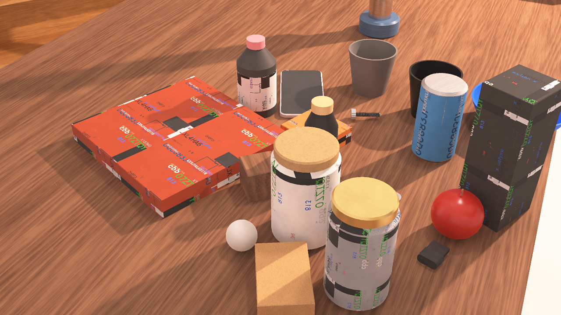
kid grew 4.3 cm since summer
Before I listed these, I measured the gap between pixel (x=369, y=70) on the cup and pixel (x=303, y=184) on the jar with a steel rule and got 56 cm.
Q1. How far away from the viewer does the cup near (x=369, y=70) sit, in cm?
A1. 143.8

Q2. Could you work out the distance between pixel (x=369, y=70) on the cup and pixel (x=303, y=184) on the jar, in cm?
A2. 56

